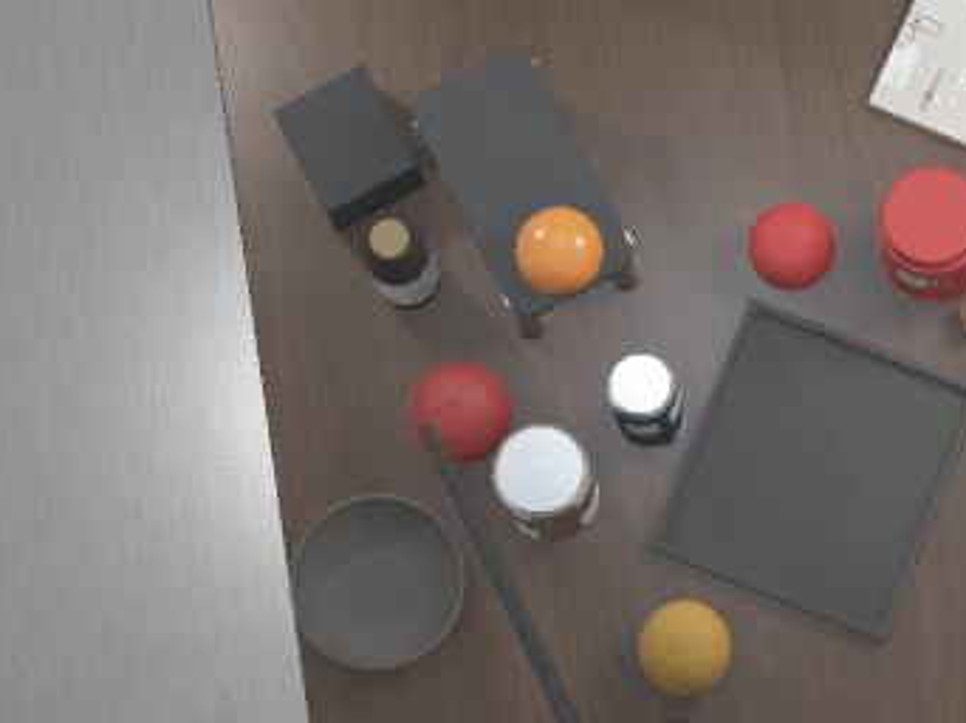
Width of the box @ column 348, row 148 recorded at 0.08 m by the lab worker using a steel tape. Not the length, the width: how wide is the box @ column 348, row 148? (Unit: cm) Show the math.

Physical span = 8.0 cm (as stated)
Answer: 8.0 cm
